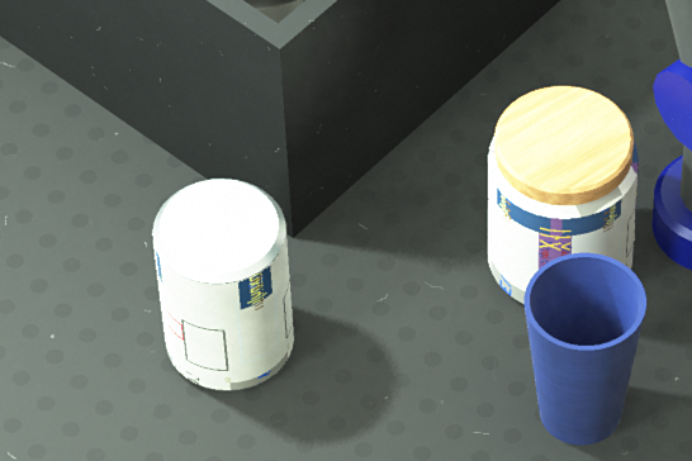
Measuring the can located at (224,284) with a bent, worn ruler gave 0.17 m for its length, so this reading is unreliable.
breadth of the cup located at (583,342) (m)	0.06
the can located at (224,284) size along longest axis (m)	0.12
